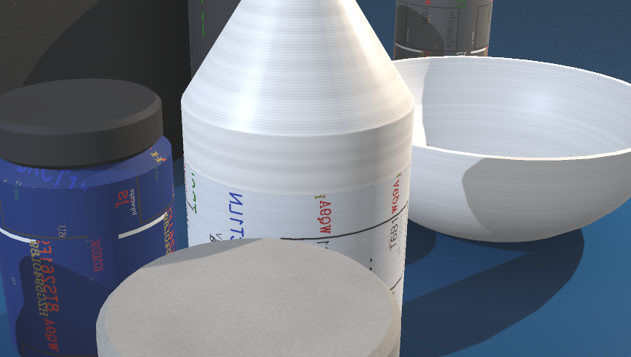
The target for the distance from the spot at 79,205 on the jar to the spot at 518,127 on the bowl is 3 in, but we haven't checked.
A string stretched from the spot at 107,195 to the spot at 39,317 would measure 2 in.
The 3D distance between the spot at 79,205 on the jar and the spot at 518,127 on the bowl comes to 12 in.
